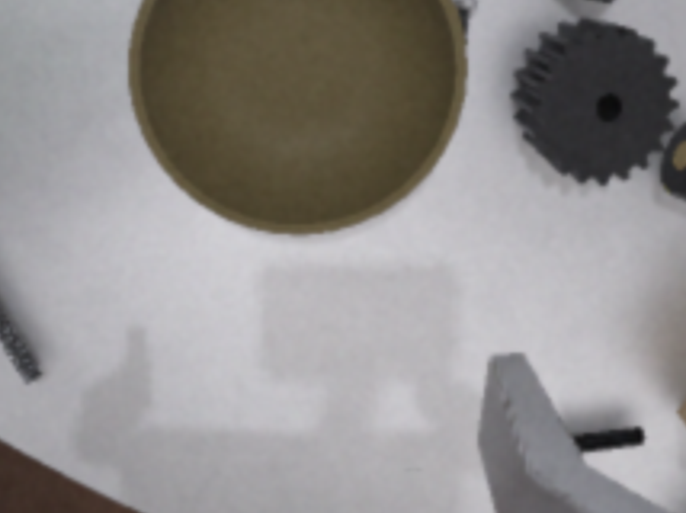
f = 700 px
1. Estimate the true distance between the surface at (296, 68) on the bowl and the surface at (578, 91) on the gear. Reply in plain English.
Measured point to point, the surface at (296, 68) on the bowl and the surface at (578, 91) on the gear are 3.1 inches apart.
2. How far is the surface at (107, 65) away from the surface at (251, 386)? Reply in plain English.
From the surface at (107, 65) to the surface at (251, 386) it is 4.6 inches.
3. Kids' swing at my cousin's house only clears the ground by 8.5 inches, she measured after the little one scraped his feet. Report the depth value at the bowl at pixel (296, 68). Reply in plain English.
The bowl at pixel (296, 68) has a depth from the camera of 7.5 inches.
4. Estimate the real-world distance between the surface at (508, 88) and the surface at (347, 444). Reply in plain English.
A straight line from the surface at (508, 88) to the surface at (347, 444) would be 5.4 inches long.
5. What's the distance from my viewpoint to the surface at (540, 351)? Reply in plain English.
The surface at (540, 351) sits 9.4 inches from the camera.
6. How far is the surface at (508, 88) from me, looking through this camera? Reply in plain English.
The surface at (508, 88) sits 7.9 inches from the camera.
